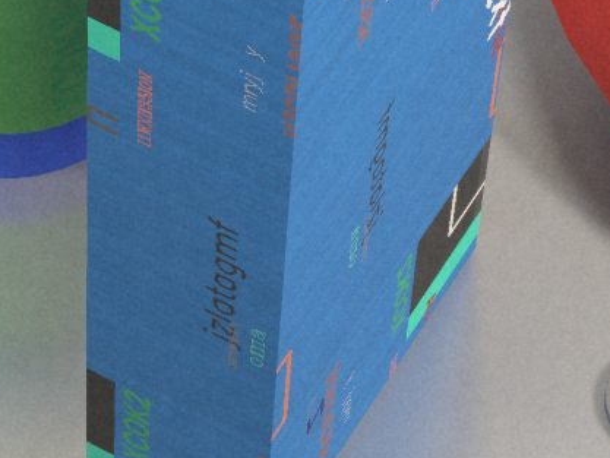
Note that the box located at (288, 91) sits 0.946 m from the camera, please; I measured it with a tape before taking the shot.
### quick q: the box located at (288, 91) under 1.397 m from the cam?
Yes

